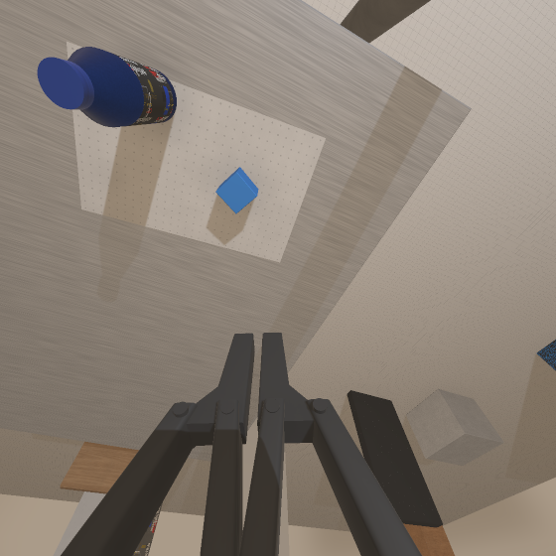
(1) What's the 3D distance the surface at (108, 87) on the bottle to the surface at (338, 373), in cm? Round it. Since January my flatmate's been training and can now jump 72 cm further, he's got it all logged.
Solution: 199
